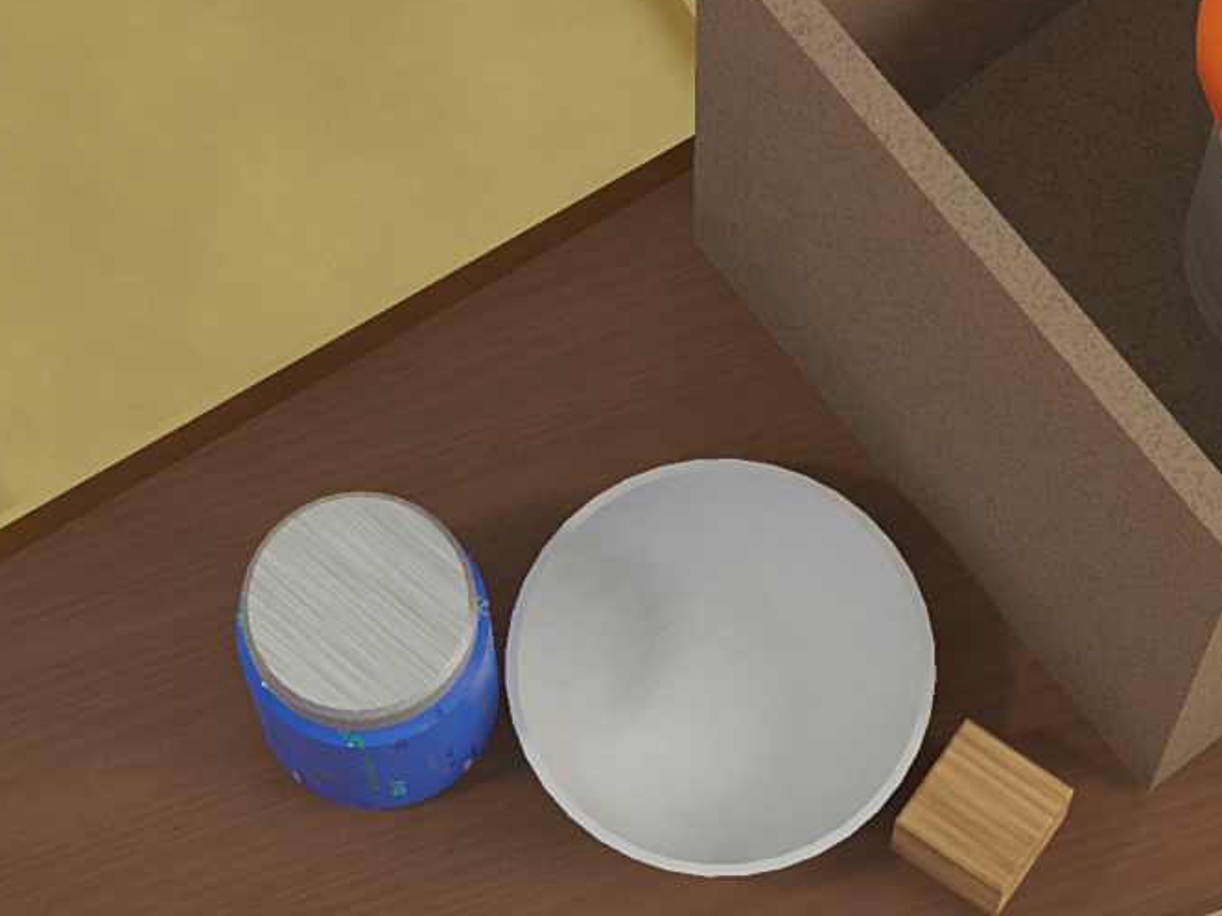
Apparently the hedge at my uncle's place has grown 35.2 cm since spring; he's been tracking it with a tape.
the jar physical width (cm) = 6.3
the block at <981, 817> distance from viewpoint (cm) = 122.6
